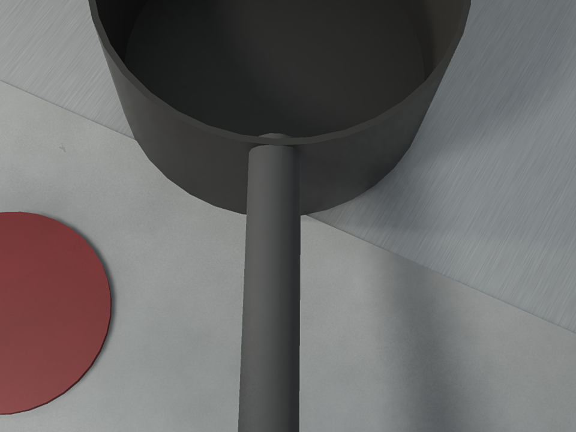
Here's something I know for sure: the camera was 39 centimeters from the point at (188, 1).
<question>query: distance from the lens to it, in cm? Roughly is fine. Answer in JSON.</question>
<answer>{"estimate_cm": 39}</answer>
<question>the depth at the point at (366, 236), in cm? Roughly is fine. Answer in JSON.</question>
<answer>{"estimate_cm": 36}</answer>
